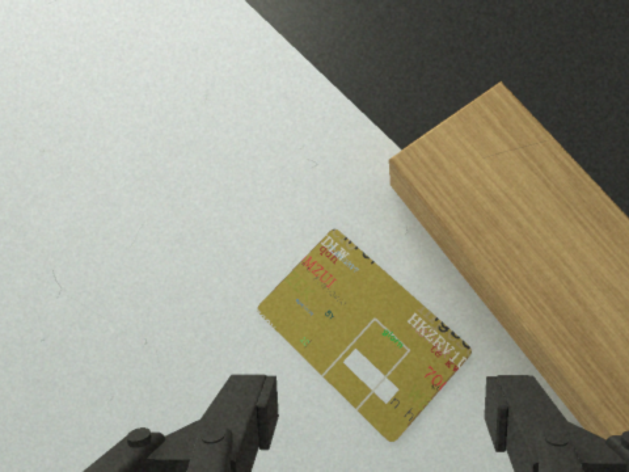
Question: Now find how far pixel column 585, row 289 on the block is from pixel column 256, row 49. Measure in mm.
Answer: 205 mm

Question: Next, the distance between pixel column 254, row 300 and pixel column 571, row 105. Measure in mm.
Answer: 182 mm

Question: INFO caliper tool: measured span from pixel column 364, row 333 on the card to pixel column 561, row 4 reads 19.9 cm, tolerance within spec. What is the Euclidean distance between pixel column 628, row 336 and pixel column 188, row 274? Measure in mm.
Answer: 192 mm

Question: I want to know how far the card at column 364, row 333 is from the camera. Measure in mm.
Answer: 248 mm

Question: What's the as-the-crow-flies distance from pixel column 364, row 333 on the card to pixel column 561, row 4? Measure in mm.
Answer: 199 mm

